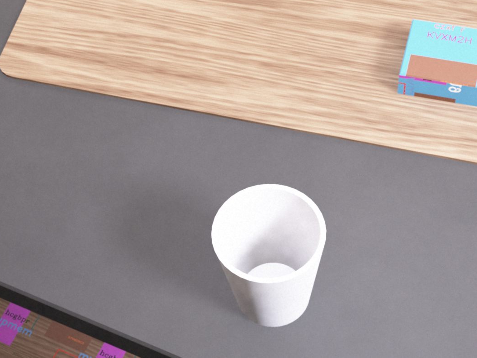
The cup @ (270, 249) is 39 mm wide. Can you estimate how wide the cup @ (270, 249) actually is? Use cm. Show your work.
Actual size = 3.9 cm (from the question)
So the width is 3.9 cm.
